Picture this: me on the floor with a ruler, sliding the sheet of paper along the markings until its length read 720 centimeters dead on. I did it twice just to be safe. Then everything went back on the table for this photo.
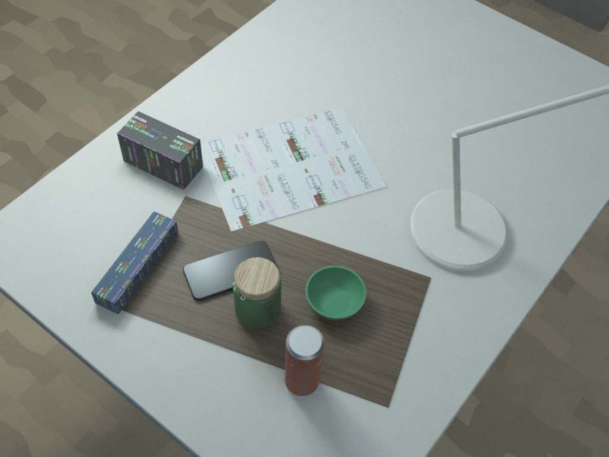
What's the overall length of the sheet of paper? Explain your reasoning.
720 centimeters can't be right, so I'll go by the picture.
Depth ≈ 140.7 cm
Edge pixels: (214, 188), (363, 145)
Size in pixels = √((363 − 214)² + (188 − 145)²) = 155 px
Focal length ≈ 760 px
True size = depth × size in pixels ÷ focal length = 140.7 × 155 ÷ 760 = 28.7 cm
